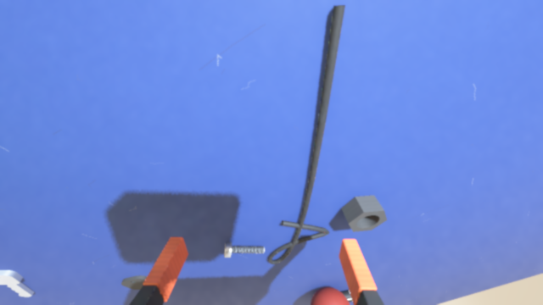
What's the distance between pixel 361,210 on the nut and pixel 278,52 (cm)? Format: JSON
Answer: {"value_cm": 11.4}
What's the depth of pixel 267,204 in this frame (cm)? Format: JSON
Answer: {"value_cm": 13.5}
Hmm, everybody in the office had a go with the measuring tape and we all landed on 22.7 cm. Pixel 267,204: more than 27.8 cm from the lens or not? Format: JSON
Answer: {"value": false}
